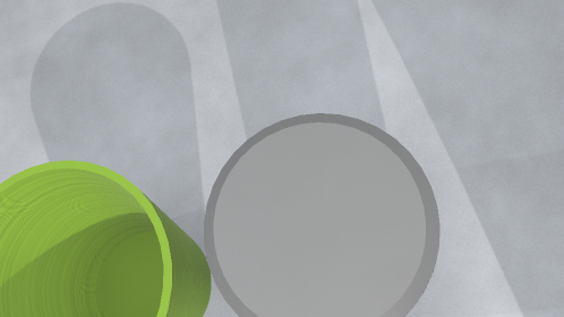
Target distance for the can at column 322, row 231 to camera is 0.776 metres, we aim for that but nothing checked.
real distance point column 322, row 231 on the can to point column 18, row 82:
0.242 metres
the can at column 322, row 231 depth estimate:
0.154 metres
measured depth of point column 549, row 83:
0.275 metres
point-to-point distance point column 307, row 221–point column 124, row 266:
0.159 metres
